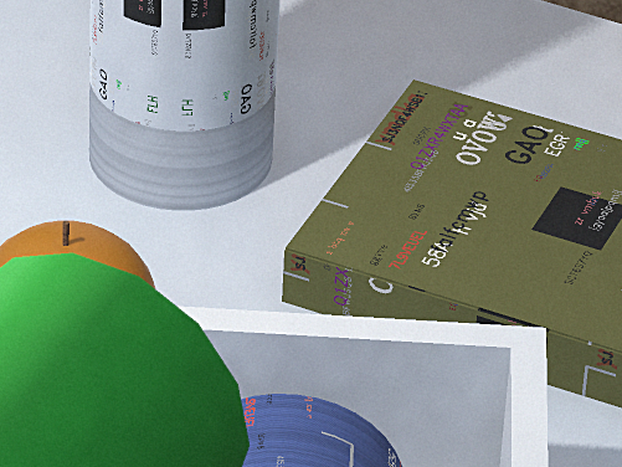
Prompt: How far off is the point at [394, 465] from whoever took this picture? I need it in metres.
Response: 1.37 m

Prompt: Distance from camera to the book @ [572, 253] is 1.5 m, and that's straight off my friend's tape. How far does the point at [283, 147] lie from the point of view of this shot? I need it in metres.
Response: 1.59 m

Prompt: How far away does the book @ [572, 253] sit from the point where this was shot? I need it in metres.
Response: 1.5 m

